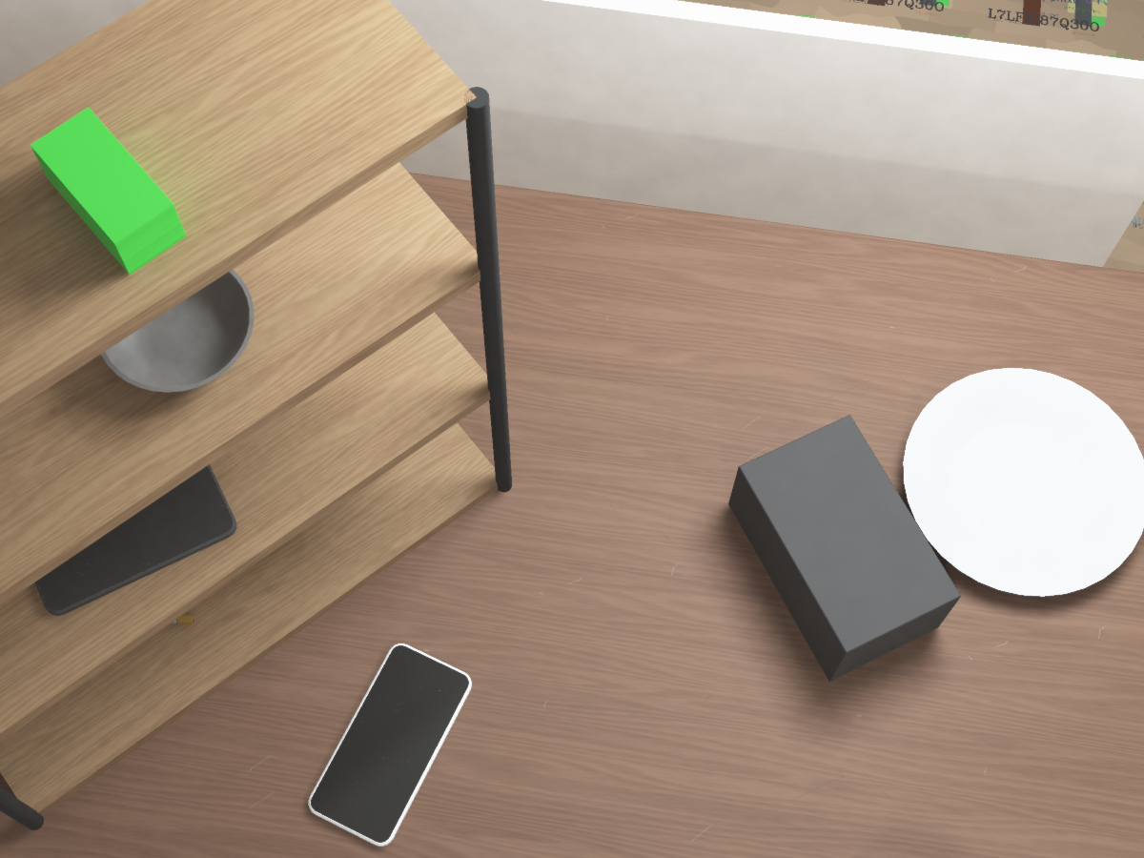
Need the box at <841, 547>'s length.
0.196 m
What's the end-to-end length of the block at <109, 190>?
0.088 m
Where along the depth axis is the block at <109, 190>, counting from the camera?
0.887 m
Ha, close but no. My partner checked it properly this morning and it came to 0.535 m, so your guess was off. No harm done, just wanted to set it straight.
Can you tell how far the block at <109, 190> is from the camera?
0.535 m
